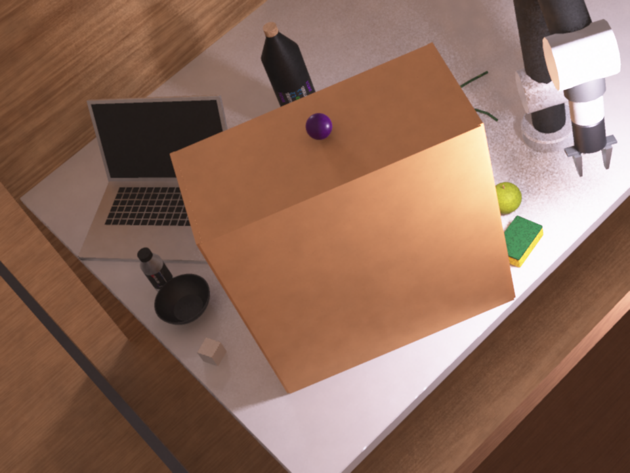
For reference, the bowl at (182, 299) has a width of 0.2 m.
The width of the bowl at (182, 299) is 0.2 m.
